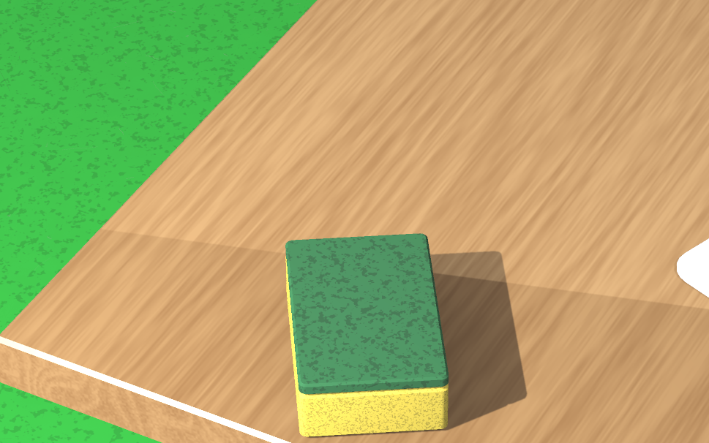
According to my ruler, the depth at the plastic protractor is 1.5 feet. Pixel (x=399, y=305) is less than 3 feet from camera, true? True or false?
false
